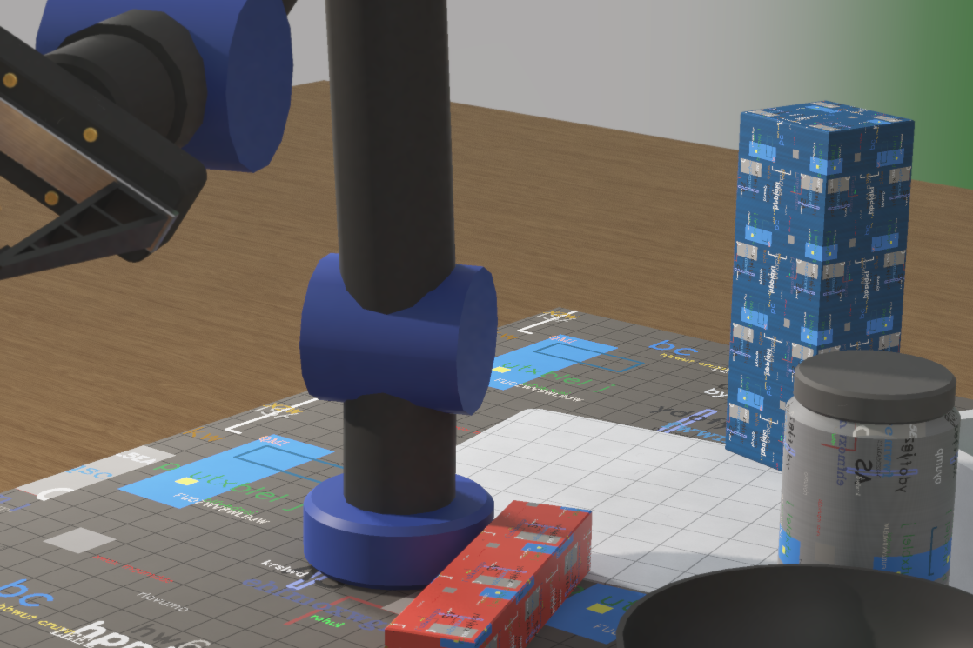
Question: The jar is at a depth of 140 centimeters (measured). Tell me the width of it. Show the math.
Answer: Depth ≈ 140.0 cm (from the question)
Edge pixels: (783, 458), (957, 471)
Apparent size = √((957 - 783)² + (471 - 458)²) = 174 px
Focal length ≈ 2440 px
Real size = depth · apparent size / focal length = 140.0 · 174 / 2440 = 10.0 cm
